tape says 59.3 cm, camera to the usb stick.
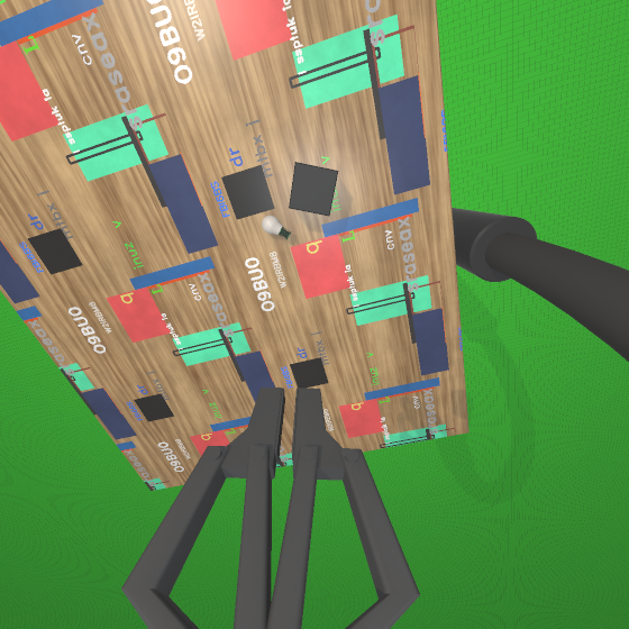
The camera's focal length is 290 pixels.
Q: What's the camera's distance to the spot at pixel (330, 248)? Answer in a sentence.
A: The spot at pixel (330, 248) sits 41.5 cm from the camera.
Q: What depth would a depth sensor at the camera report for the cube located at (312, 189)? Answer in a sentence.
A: The camera sees the cube located at (312, 189) at a depth of 33.7 cm.
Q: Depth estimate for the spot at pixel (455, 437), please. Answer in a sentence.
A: In camera coordinates, the spot at pixel (455, 437) has a depth of 147.1 cm.
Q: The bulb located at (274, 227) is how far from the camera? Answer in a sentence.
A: The distance from the camera to the bulb located at (274, 227) is 38.3 cm.
